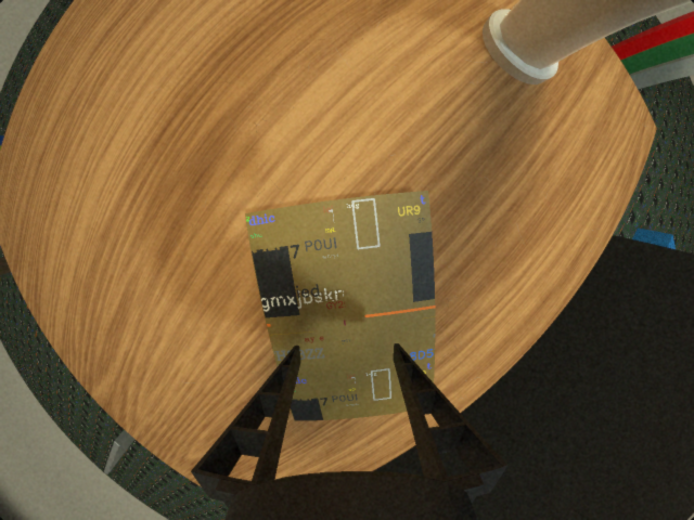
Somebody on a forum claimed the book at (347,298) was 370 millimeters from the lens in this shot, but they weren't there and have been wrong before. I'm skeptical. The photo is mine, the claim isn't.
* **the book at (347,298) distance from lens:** 211 millimeters
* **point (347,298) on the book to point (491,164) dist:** 177 millimeters
